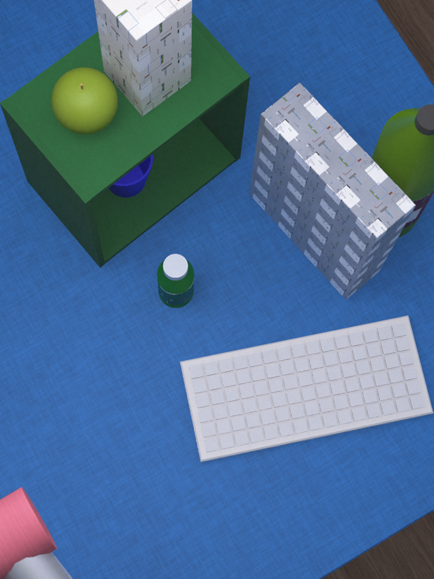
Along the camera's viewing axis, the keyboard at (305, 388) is 1.61 m out.
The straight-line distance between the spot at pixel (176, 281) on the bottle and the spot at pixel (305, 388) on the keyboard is 0.22 m.
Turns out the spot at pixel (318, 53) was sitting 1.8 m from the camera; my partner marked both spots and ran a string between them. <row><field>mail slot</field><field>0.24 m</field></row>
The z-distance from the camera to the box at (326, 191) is 1.47 m.
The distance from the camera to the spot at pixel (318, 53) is 1.8 m.
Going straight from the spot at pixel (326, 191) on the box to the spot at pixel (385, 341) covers 0.3 m.
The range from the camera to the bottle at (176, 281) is 1.6 m.
